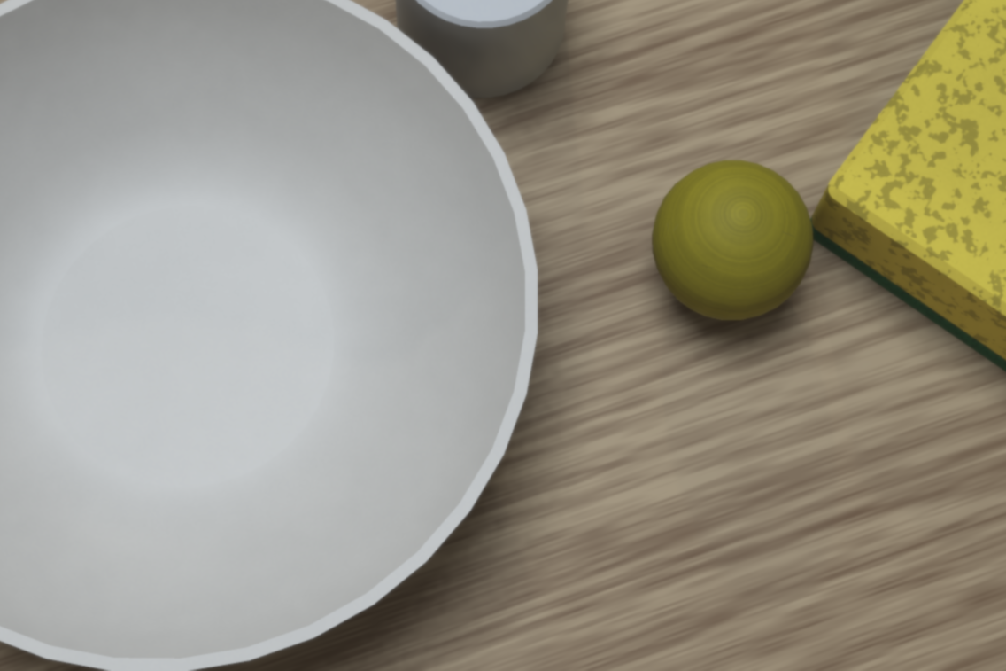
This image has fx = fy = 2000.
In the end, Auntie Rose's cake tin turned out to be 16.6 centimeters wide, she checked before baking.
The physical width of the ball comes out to 3.9 centimeters.
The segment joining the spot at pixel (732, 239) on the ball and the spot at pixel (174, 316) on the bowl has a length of 14.4 centimeters.
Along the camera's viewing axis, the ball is 48.4 centimeters out.
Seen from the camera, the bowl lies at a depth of 51.4 centimeters.
